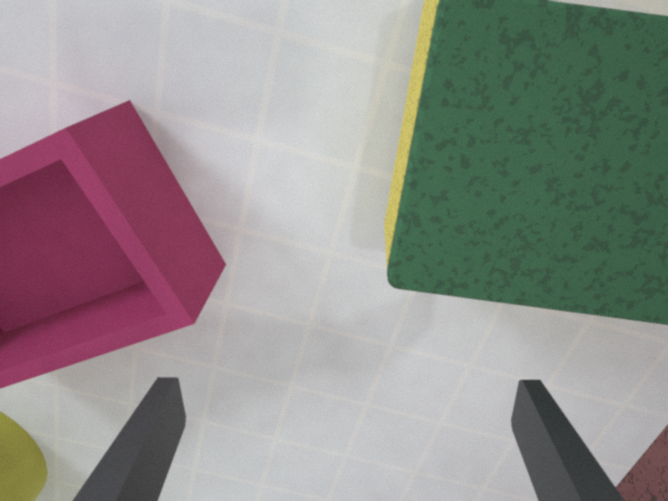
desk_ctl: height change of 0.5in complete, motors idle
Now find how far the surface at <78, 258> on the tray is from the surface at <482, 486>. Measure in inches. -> 7.7in
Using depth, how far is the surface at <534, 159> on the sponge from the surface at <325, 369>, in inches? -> 4.7in
